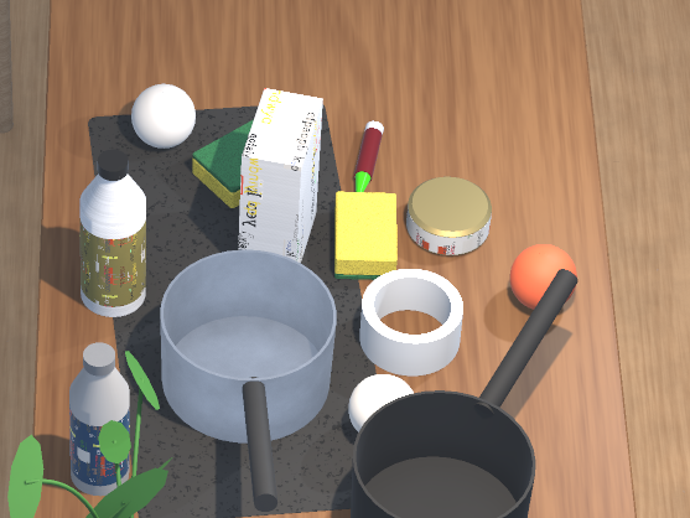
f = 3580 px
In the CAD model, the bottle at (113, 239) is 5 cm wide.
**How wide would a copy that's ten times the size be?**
50 cm

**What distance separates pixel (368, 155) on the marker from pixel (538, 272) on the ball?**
Approx. 21 cm

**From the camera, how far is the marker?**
Approx. 294 cm

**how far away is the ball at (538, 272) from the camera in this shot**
Approx. 280 cm

